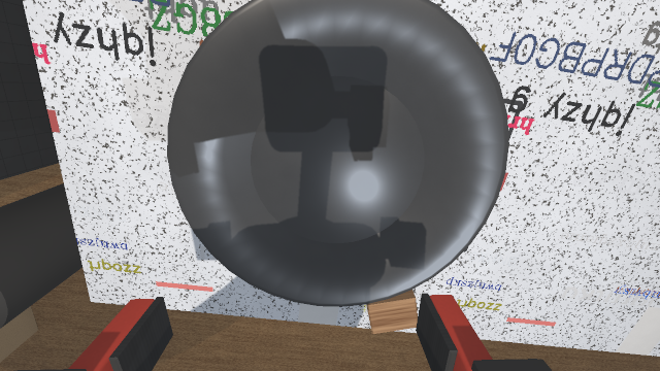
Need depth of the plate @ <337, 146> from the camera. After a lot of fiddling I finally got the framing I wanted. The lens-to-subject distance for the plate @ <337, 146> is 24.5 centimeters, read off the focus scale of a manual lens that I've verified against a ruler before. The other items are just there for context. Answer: 24.5 centimeters
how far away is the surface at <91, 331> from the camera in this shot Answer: 172.4 centimeters
